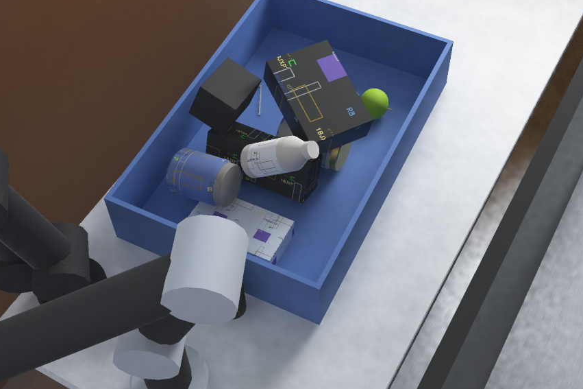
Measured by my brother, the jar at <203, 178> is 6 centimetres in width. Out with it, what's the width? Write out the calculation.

Real span = 6.0 cm (your figure)
So the width is 6.0 cm.
